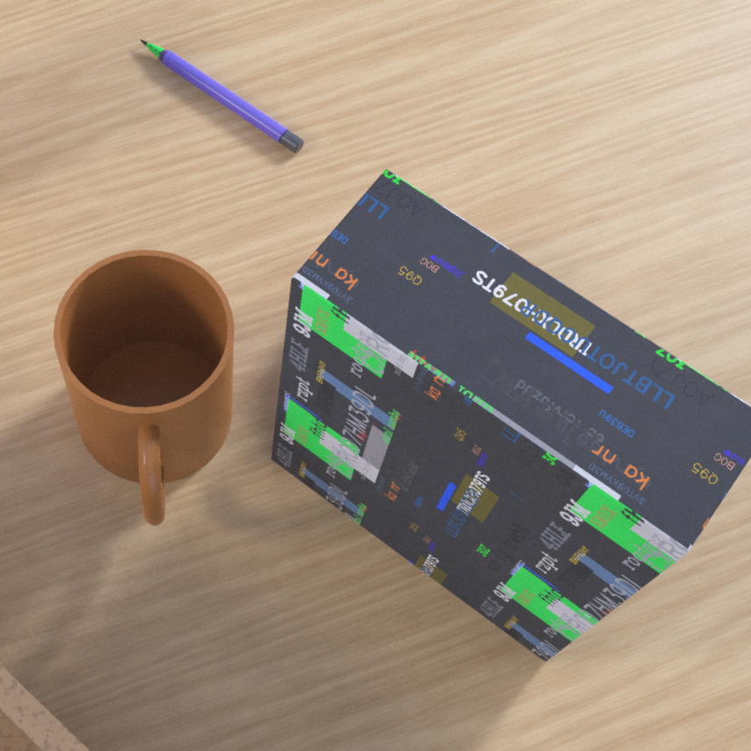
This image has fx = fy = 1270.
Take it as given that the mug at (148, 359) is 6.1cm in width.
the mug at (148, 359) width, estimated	6.1cm
